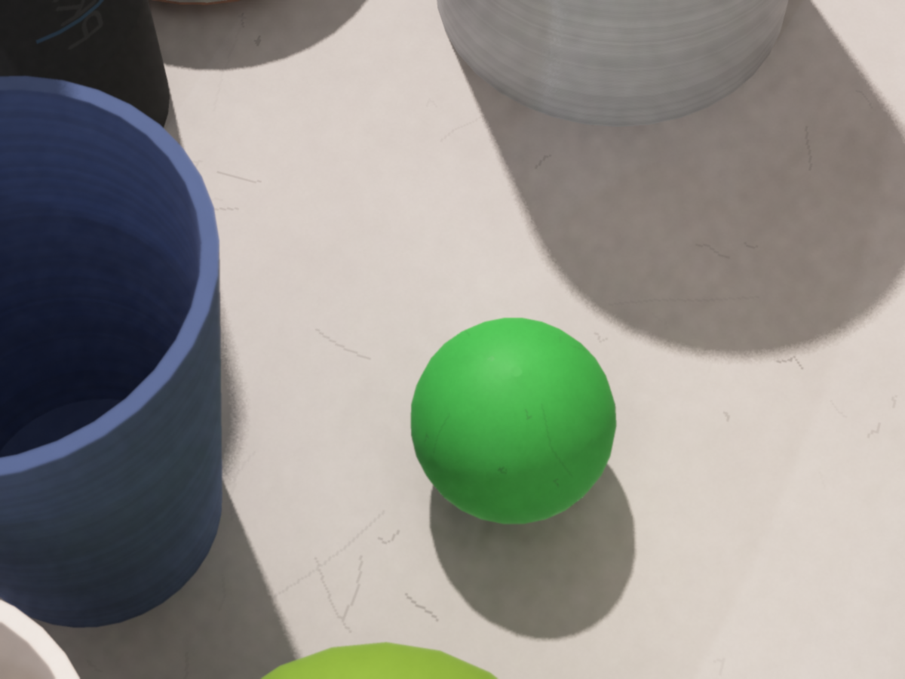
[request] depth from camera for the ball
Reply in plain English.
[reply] Depth: 322 mm.
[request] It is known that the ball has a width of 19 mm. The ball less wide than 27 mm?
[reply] Yes.
